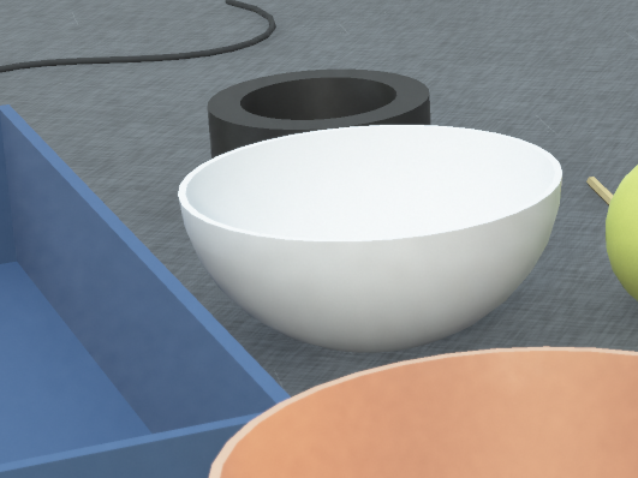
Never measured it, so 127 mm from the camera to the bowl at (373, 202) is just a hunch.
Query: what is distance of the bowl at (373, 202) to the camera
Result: 1067 mm
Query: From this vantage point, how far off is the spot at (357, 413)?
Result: 708 mm
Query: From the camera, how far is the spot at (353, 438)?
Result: 709 mm
